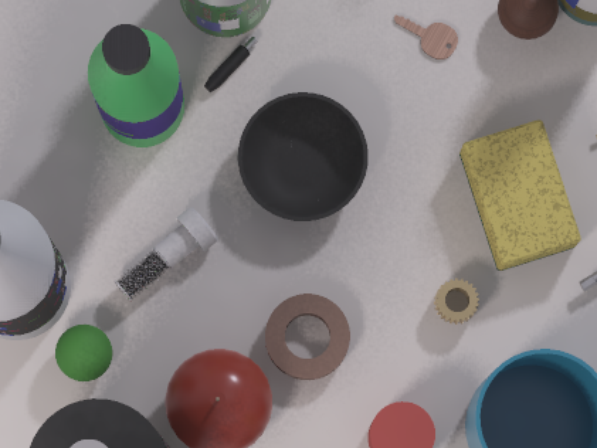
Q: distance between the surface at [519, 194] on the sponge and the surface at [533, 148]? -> Around 0.03 m
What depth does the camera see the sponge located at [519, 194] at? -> Around 2.06 m
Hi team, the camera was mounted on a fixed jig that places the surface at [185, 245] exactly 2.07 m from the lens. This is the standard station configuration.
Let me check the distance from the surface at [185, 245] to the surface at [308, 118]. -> Around 0.13 m
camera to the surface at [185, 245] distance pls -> 2.07 m
